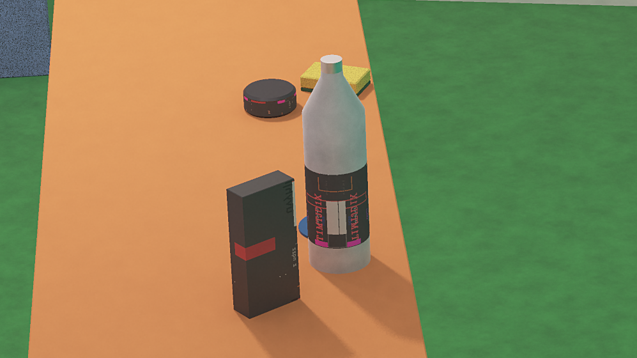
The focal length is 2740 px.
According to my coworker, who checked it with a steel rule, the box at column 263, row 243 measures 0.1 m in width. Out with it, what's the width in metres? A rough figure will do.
0.1
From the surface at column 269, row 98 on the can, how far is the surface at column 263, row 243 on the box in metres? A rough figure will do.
0.7
